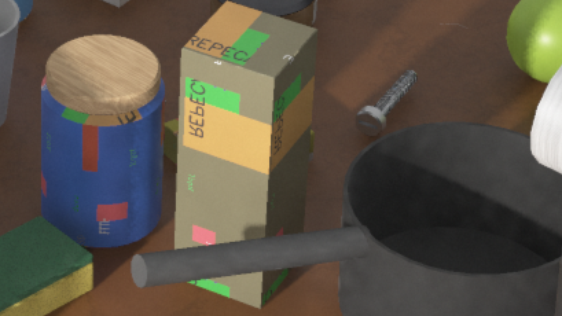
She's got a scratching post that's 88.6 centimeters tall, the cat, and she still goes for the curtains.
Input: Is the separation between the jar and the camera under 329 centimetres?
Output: Yep.
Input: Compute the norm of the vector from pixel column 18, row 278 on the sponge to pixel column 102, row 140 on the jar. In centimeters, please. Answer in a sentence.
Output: I get 11 centimetres.
